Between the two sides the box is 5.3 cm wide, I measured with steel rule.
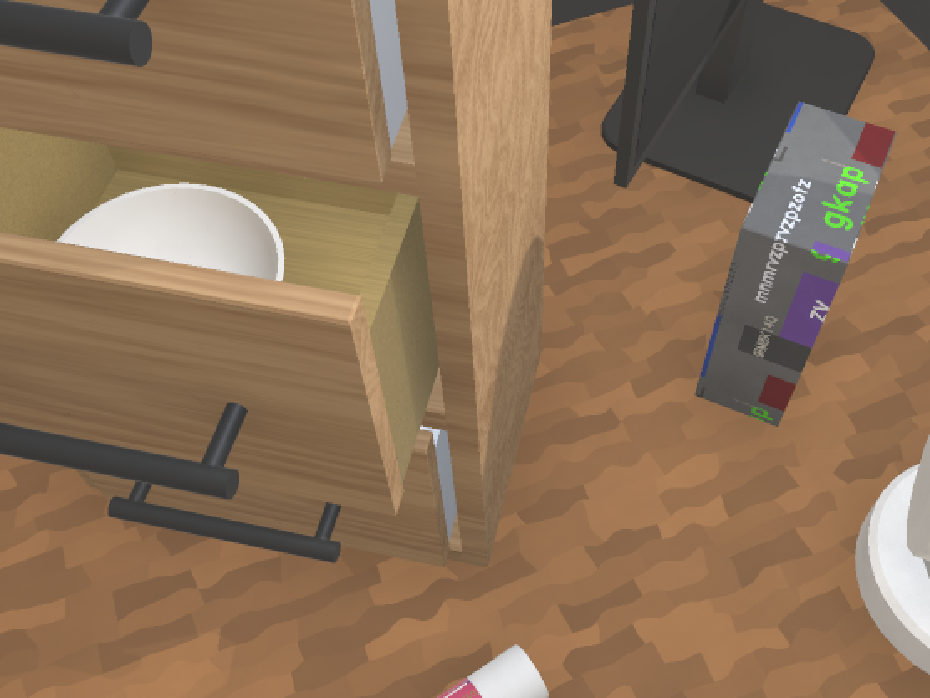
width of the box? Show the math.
Real size ≈ 5.3 cm (as stated)
Answer: 5.3 cm
